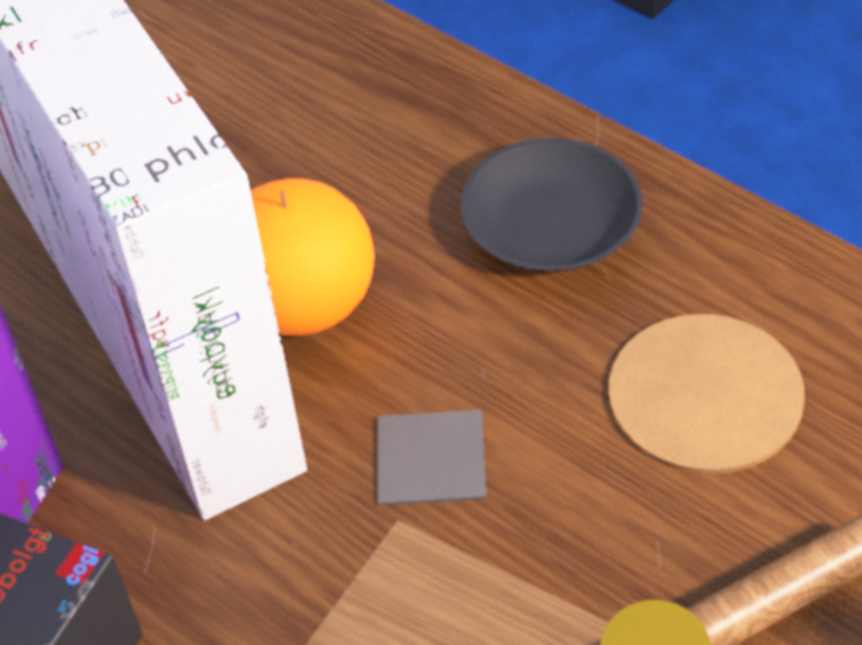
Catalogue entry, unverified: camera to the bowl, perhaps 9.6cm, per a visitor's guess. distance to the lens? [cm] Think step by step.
True span ≈ 10.1 cm
Edge pixels: (461, 204), (642, 204)
Span in the image = 642 - 461 = 181 px
Focal length ≈ 1730 px
Depth = focal length × true span / span in the image = 1730 × 10.1 / 181 = 96.5 cm
